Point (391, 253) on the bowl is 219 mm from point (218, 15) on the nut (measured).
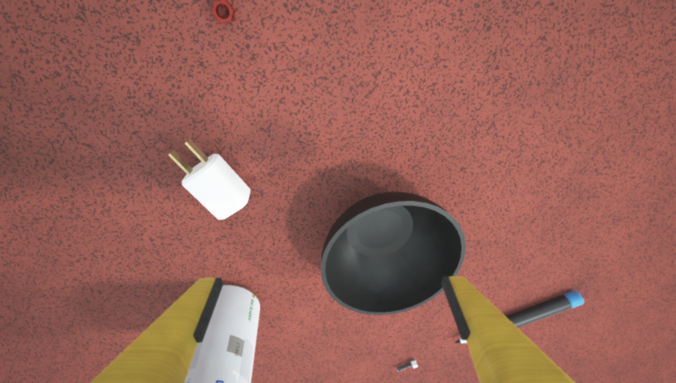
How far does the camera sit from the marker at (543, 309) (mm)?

333 mm.

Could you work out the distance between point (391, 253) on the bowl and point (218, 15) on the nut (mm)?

219 mm.

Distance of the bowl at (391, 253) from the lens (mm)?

272 mm.

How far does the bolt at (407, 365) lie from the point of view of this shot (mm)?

362 mm.

